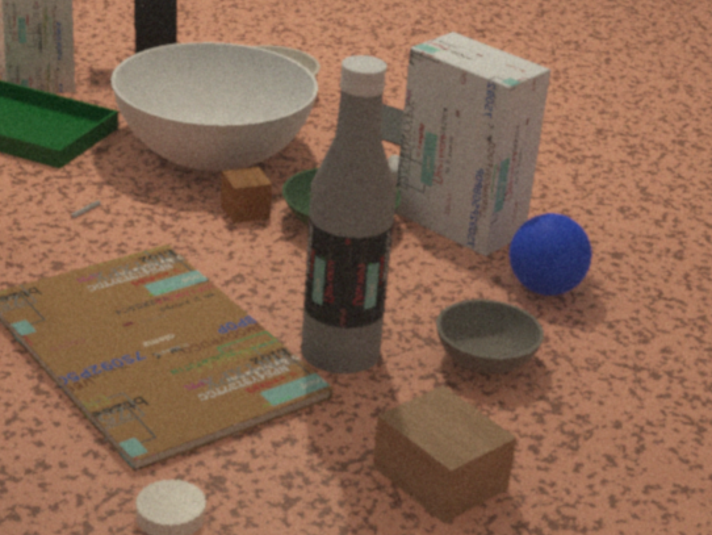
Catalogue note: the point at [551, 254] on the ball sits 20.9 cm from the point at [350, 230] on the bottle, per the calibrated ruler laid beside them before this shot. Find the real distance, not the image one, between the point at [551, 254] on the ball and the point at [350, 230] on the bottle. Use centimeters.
20.9 cm.

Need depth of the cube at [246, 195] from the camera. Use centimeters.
120.8 cm.

